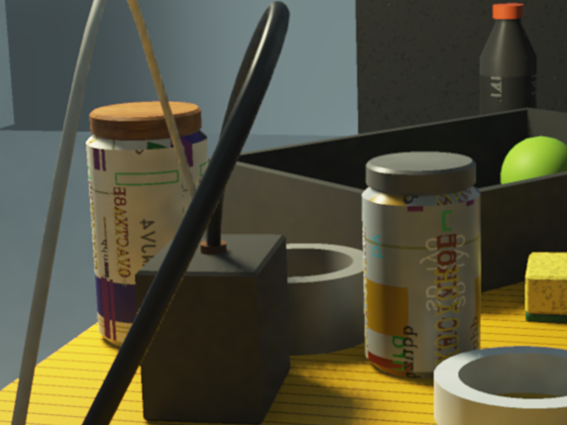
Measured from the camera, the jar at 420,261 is 806mm away.
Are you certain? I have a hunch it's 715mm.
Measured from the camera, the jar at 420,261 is 806mm away.
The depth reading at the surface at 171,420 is 770mm.
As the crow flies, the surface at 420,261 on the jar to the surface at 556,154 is 423mm.
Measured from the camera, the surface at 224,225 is 1150mm away.
